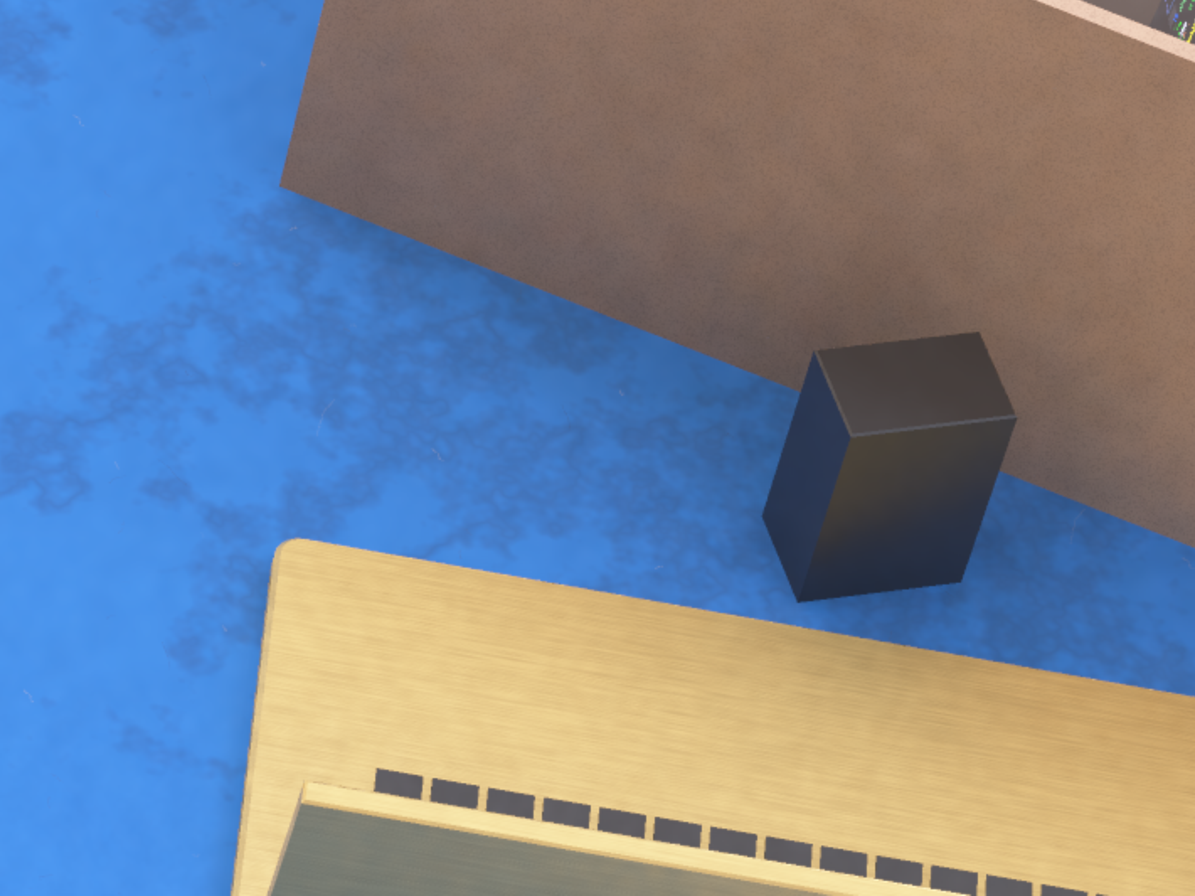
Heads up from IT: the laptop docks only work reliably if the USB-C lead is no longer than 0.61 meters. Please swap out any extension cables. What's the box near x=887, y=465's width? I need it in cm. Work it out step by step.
Distance ~ 302.6 cm
Edge pixels: (774, 480), (1003, 454)
Size in the image = sqrt((1003 - 774)**2 + (480 - 454)**2) = 230 px
Focal length ~ 8790 px
True size = distance * size in the image / focal length = 302.6 * 230 / 8790 = 7.9 cm
